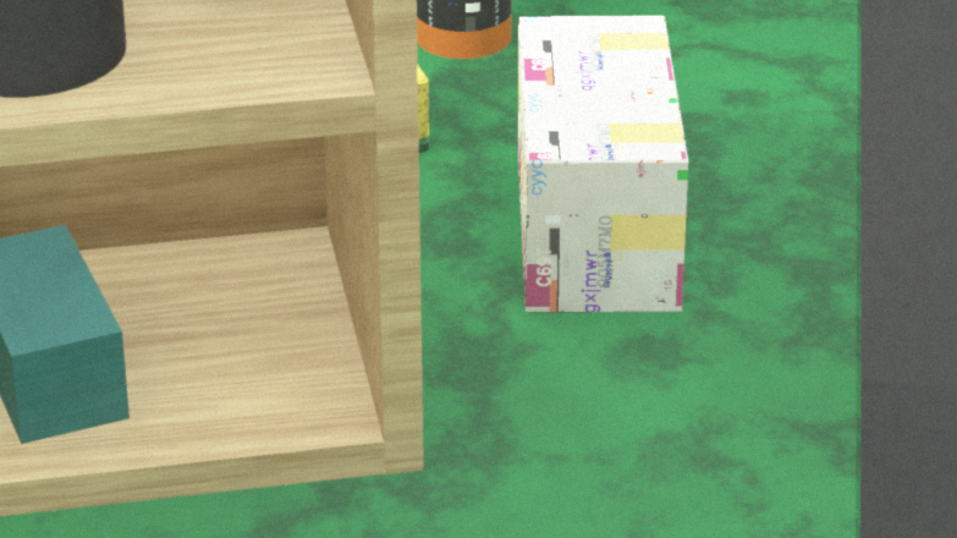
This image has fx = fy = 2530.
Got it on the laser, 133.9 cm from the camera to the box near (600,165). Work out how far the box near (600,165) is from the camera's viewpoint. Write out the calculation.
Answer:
Depth = 133.9 cm, as given
Answer: 133.9 cm
